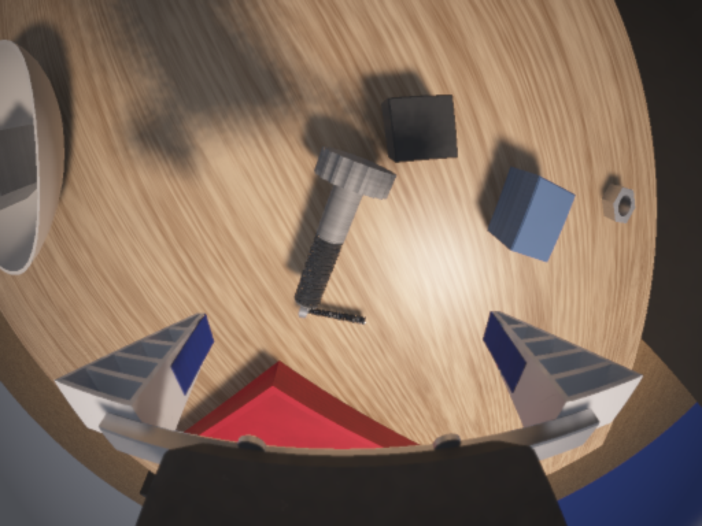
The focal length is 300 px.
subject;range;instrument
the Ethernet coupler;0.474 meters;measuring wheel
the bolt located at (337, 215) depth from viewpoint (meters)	0.142
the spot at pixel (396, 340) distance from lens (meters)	0.209
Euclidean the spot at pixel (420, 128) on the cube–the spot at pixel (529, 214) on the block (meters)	0.072
